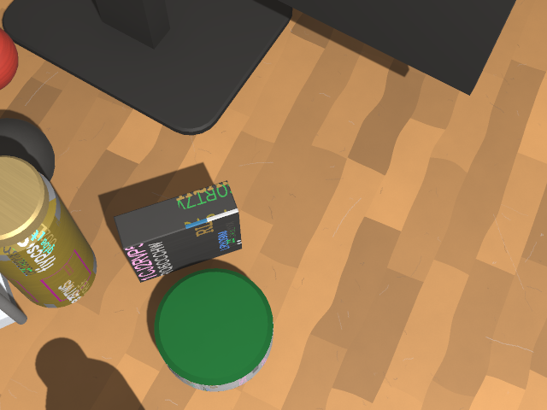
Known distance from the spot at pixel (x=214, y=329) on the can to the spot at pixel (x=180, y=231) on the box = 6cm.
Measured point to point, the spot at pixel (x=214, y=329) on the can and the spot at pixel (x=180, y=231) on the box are 6cm apart.
